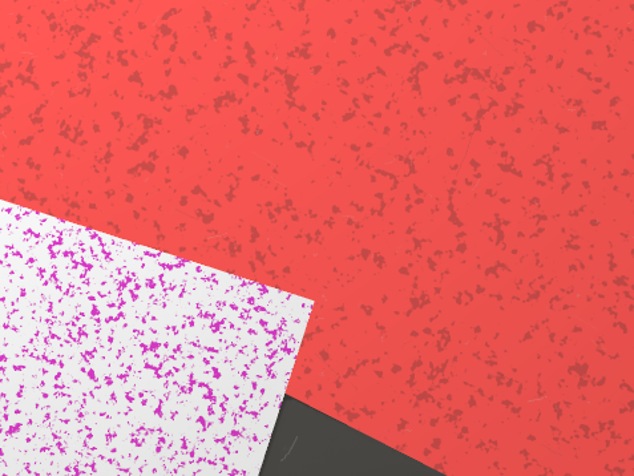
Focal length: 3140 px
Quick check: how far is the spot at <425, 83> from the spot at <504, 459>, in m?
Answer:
Just about 0.27 m.
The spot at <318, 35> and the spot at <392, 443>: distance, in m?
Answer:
0.29 m
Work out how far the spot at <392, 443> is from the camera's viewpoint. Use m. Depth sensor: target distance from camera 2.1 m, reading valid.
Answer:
Depth: 2.1 m.
